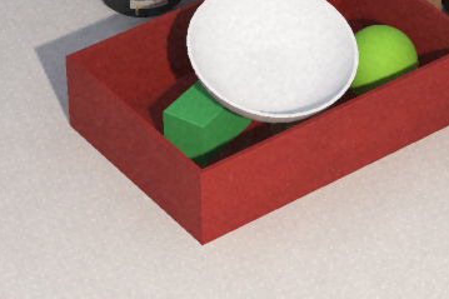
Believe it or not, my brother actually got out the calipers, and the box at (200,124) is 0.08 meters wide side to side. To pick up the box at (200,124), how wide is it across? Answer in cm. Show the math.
Actual span ≈ 8.0 cm (from the question)
No estimate is needed, so the answer is 8.0 cm.
